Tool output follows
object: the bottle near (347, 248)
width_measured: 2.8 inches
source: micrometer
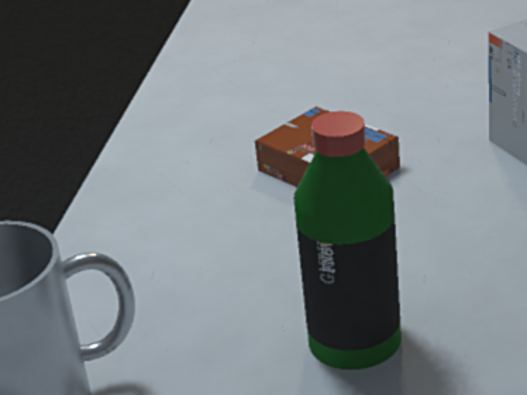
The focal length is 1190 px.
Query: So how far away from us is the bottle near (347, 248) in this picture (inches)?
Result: 33.6 inches
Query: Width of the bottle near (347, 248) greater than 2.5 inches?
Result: Yep
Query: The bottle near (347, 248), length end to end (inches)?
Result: 8 inches
